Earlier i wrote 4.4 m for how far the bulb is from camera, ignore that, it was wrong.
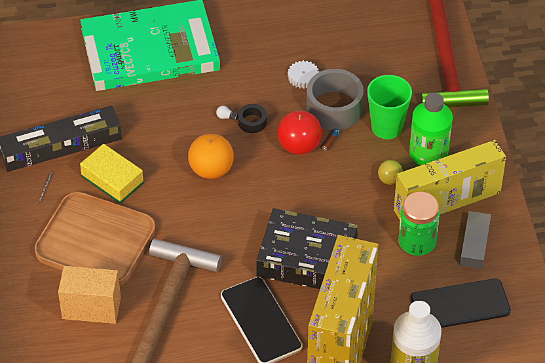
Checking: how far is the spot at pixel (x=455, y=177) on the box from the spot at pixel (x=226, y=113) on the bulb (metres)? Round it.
0.4 m
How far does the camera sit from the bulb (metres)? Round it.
3.2 m
